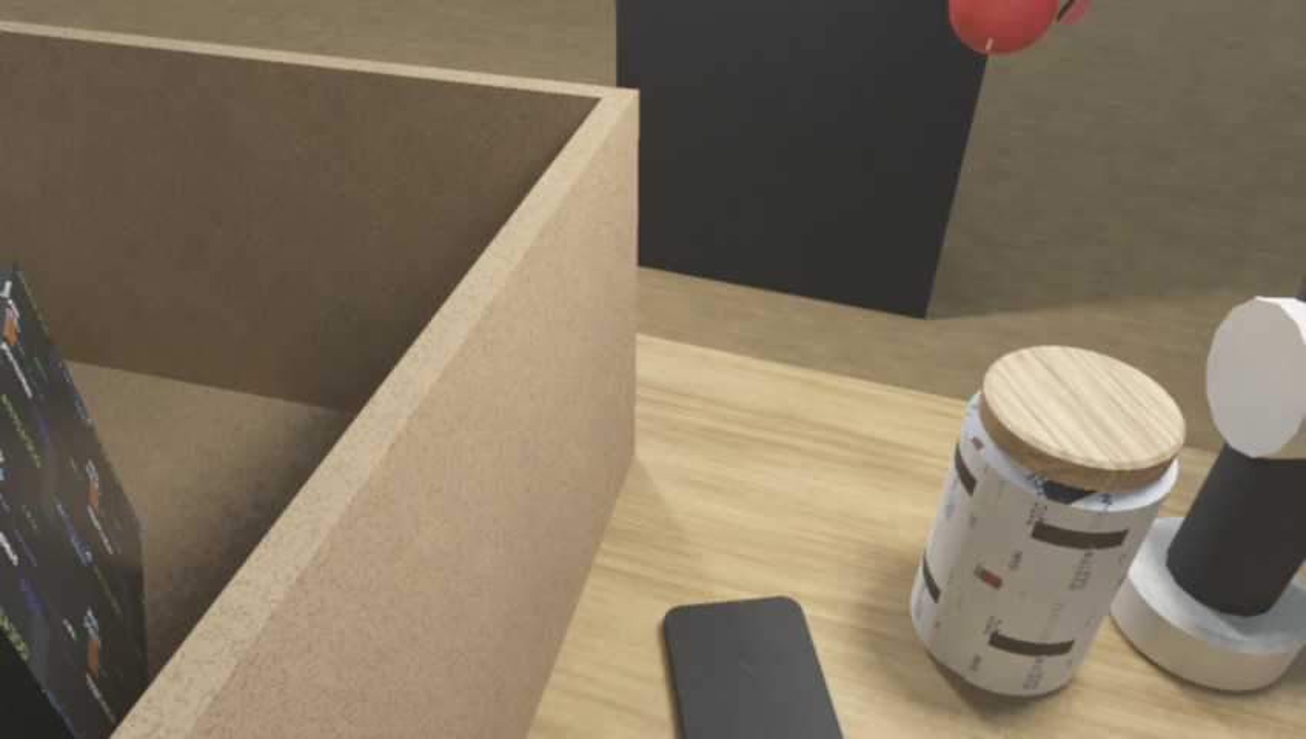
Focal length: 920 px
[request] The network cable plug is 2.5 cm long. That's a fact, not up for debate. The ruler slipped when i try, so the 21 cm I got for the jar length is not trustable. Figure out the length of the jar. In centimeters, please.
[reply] It comes to about 15.6 cm.
